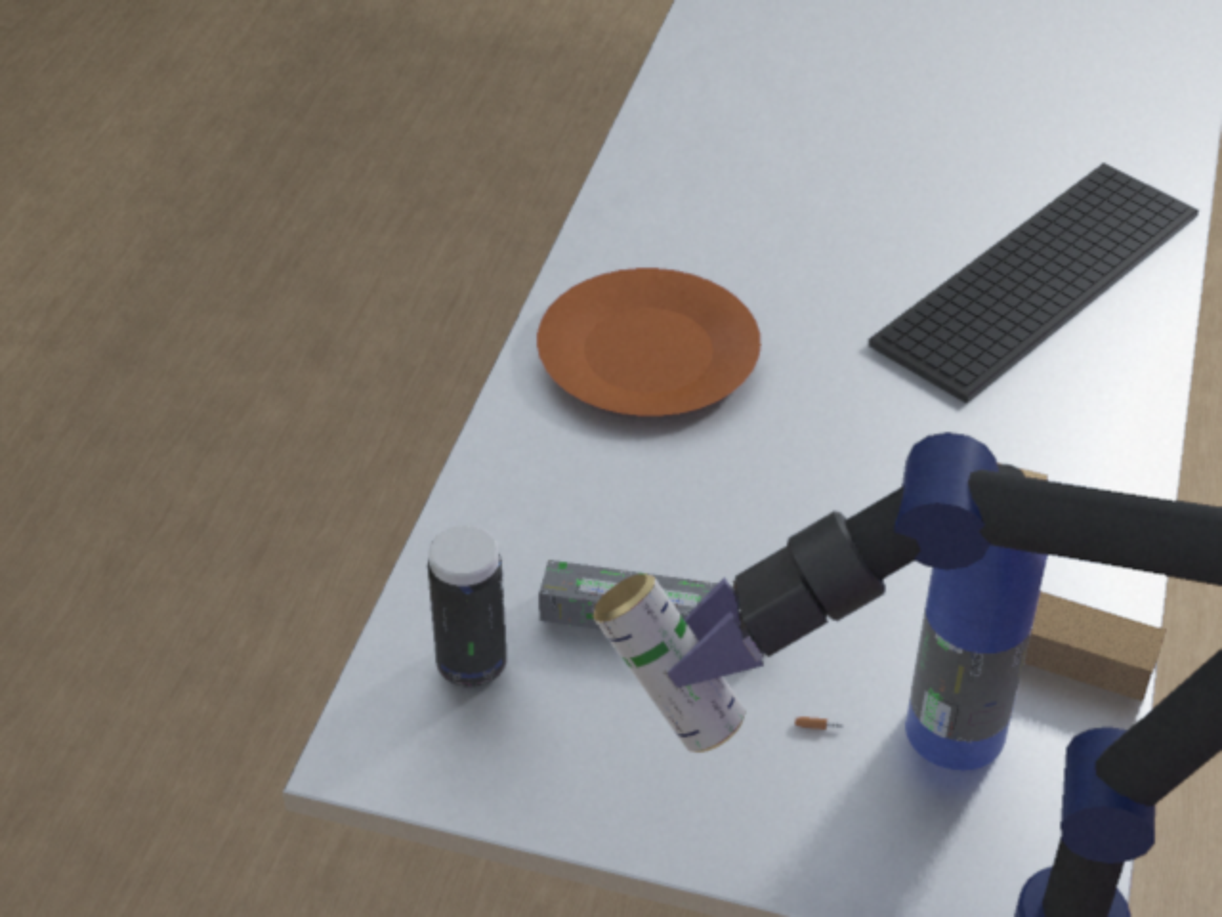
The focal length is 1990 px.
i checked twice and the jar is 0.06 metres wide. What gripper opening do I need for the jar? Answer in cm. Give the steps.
True size = 6.0 cm (given)
Answer: 6.0 cm
